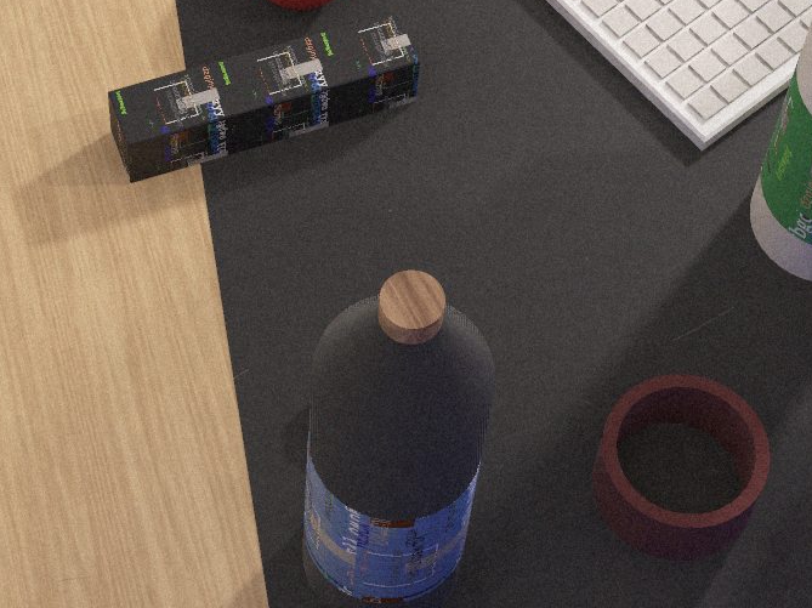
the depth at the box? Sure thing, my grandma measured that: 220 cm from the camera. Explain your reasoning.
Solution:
Distance ≈ 220.0 cm (your figure)
So the depth is 220.0 cm.
